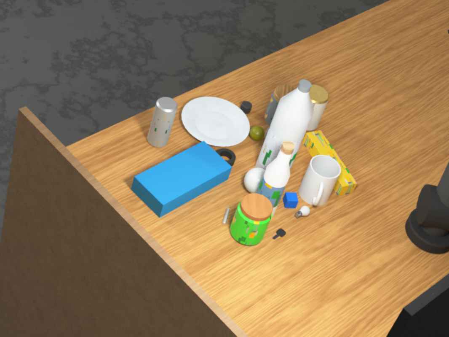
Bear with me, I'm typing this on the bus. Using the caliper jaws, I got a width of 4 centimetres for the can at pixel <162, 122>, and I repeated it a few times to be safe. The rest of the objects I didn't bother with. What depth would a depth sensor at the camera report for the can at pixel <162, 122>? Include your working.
True size ≈ 4.0 cm (given)
Endpoints: (152, 119), (172, 124)
Size in the image = √((172 − 152)² + (124 − 119)²) = 21 px
Focal length ≈ 1070 px
Depth = focal length × true size / size in the image = 1070 × 4.0 / 21 = 203.8 cm
